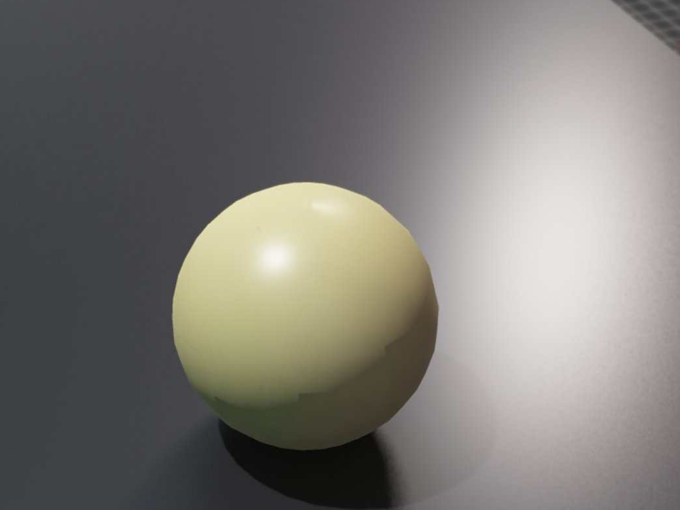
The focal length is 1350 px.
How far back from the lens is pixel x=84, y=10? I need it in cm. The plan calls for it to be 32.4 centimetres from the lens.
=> It's 39 centimetres away.
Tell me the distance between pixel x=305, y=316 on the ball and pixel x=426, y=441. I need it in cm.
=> Approximately 4.5 centimetres.
